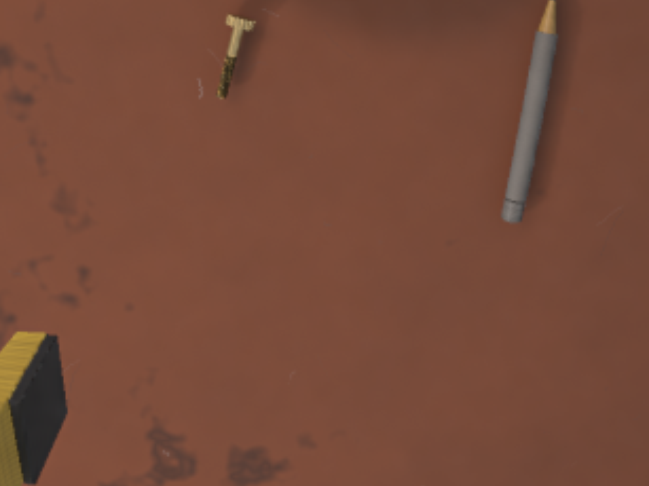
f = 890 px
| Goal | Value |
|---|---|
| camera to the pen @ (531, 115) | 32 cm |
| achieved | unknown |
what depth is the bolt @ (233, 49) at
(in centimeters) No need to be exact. roughly 36 cm
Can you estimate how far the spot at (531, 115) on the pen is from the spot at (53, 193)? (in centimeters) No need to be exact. roughly 21 cm
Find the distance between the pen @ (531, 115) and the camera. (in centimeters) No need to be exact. roughly 37 cm
